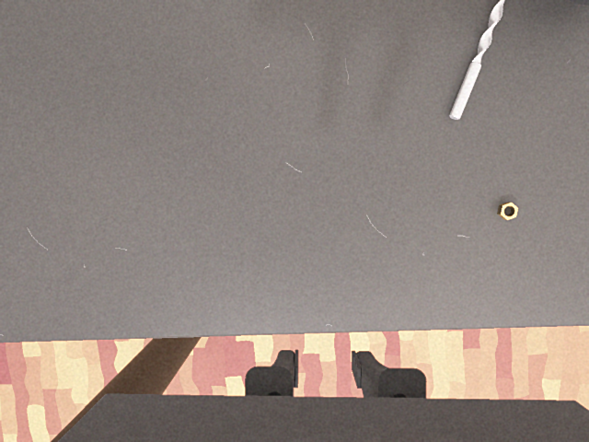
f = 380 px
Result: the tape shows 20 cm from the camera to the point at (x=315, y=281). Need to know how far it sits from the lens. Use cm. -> 20 cm
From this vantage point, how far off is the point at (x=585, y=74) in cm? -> 18.7 cm
